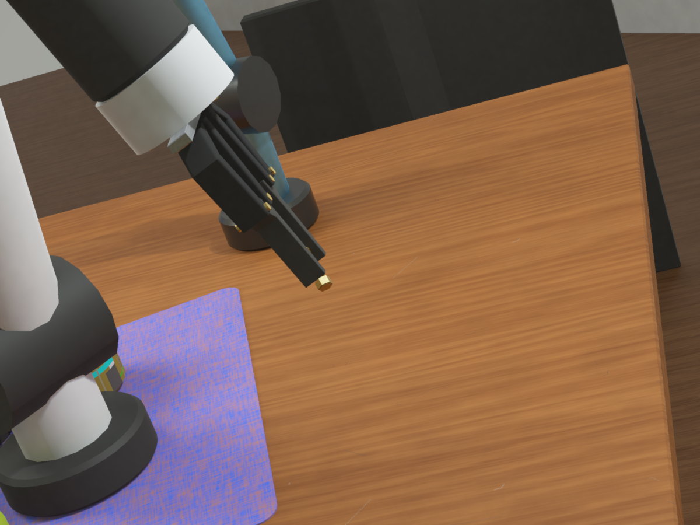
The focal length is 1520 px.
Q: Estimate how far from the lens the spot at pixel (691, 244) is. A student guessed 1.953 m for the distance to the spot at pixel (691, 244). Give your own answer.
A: 2.885 m.
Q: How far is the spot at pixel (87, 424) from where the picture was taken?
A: 1.141 m.
